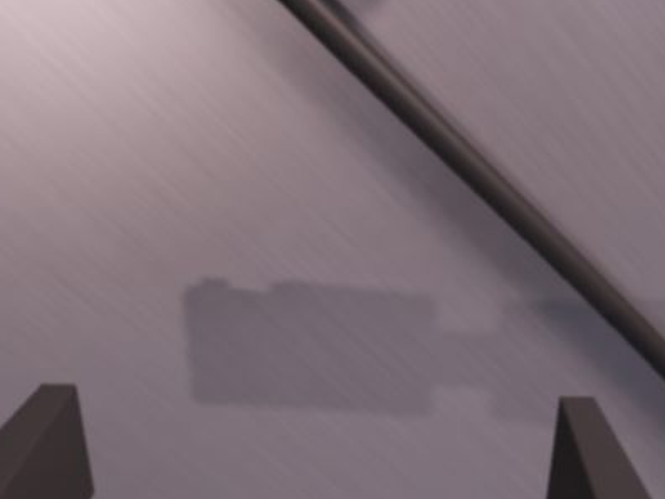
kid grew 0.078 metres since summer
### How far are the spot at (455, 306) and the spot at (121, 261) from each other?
0.063 metres

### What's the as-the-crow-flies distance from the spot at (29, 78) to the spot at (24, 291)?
0.041 metres

